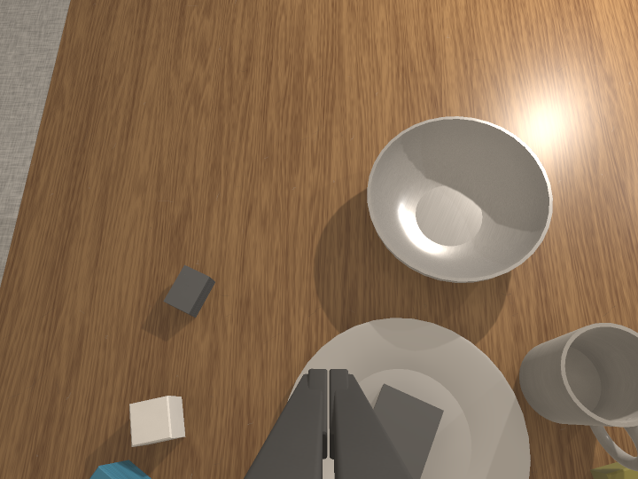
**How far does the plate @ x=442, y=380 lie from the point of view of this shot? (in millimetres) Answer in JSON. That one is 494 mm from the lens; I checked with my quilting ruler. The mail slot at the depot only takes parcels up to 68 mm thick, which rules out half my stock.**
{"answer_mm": 494}

